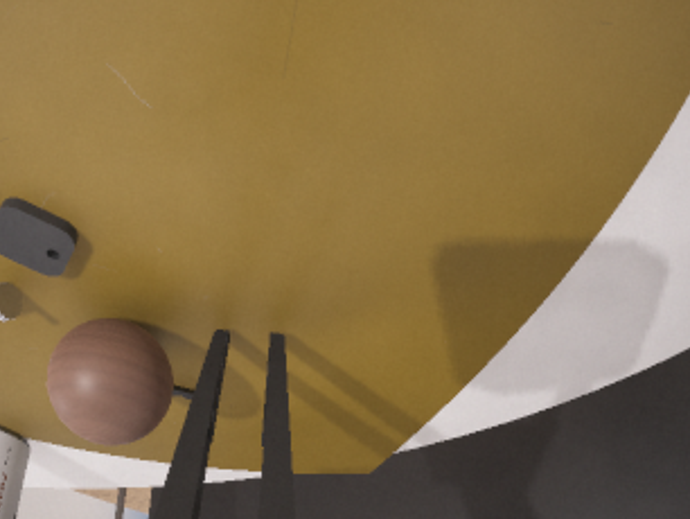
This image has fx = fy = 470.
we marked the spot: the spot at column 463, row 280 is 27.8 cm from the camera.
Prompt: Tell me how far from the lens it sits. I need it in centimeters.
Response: Using the given value, 27.8 cm.

